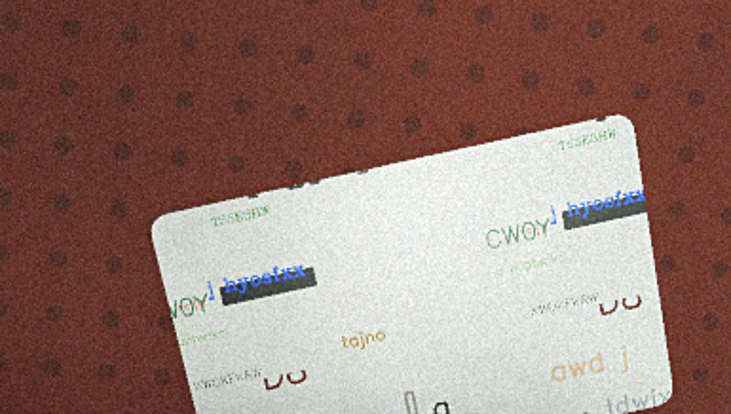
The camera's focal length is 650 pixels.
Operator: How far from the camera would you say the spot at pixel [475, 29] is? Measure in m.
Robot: In camera coordinates, the spot at pixel [475, 29] has a depth of 0.114 meters.
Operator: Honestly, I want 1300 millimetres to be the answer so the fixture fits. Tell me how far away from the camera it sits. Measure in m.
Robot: The spot at pixel [475, 29] has a depth from the camera of 0.114 meters.
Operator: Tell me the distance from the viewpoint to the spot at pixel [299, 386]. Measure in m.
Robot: The scene depth at the spot at pixel [299, 386] is 0.115 meters.
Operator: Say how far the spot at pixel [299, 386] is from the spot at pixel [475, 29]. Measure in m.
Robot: The distance from the spot at pixel [299, 386] to the spot at pixel [475, 29] is 0.07 meters.
